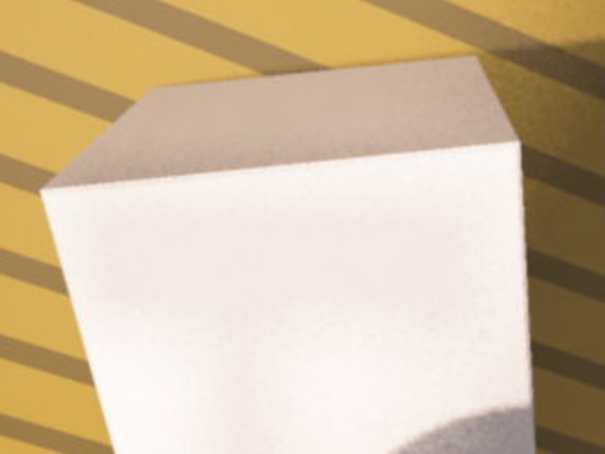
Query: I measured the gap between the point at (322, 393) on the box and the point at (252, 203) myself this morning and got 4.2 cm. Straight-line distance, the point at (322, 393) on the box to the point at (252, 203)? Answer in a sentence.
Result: The straight-line distance between the point at (322, 393) on the box and the point at (252, 203) is 4.2 cm.
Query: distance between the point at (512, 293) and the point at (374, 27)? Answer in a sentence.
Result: The 3D distance between the point at (512, 293) and the point at (374, 27) comes to 10.1 cm.
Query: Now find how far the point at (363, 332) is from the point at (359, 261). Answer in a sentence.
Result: The Euclidean distance from the point at (359, 261) to the point at (363, 332) measures 1.5 cm.
